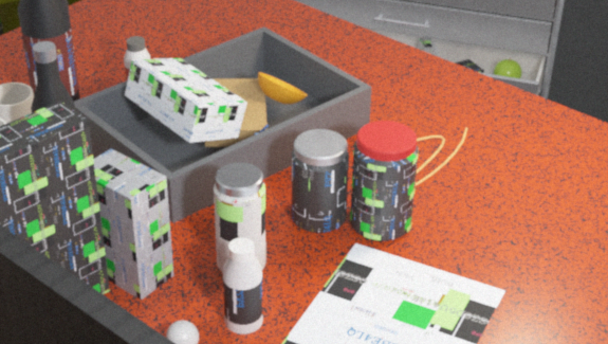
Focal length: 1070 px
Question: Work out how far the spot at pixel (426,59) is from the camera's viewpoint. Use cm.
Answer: 188

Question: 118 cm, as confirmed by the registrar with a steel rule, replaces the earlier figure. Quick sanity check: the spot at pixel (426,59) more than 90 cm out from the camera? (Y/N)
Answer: Y

